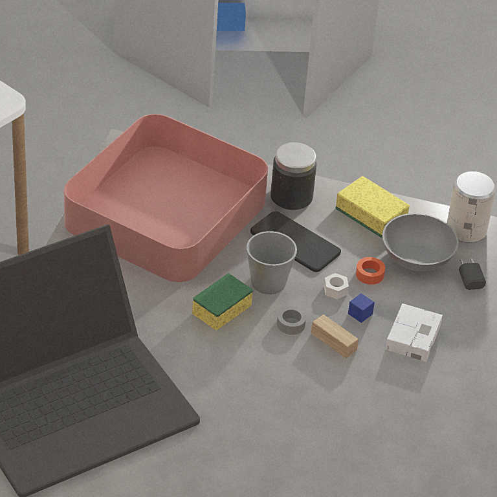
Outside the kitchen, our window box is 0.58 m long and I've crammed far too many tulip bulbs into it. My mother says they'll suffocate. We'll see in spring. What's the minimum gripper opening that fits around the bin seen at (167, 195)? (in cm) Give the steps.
Distance ≈ 298.8 cm
Edges: (92, 160), (239, 231)
Size in the image = √((239 − 92)² + (231 − 160)²) = 163 px
Focal length ≈ 1690 px
True size = distance × size in the image / focal length = 298.8 × 163 / 1690 = 28.8 cm
